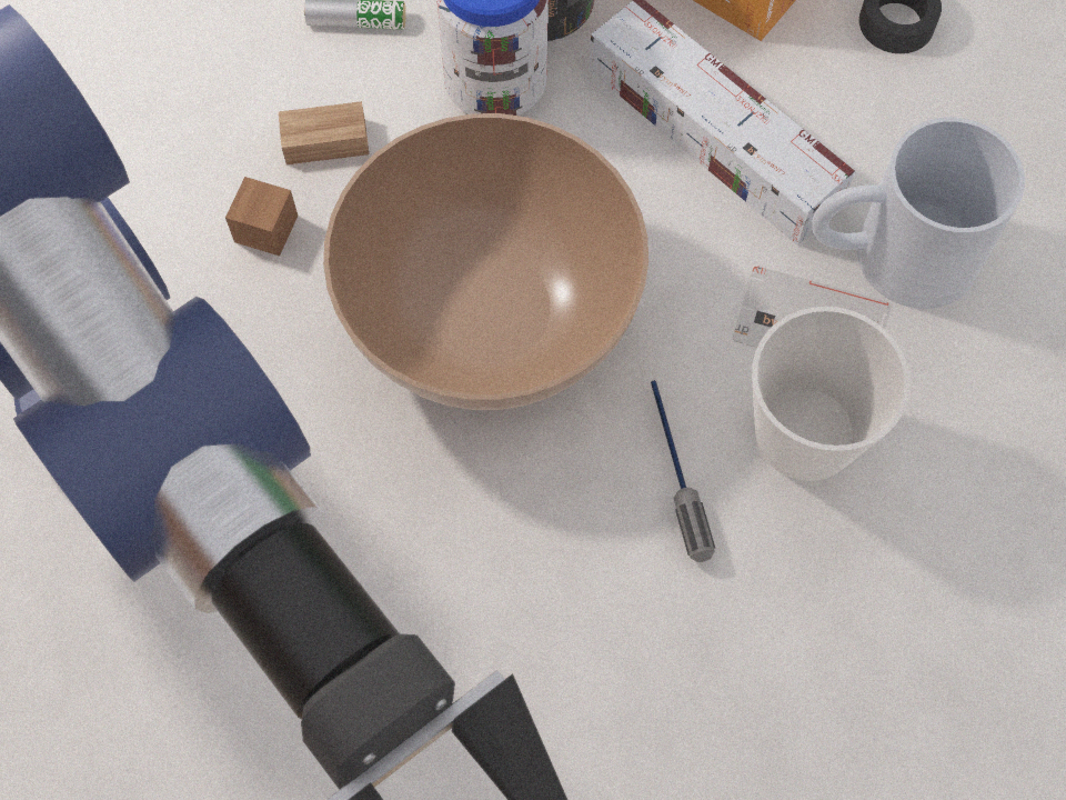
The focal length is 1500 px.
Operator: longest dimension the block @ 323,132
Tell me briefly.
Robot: Approximately 2.1 in.
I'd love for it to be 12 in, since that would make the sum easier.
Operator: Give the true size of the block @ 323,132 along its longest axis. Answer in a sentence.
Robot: It comes to about 2.1 in.
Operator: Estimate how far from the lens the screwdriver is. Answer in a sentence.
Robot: I'd say 33.6 in.
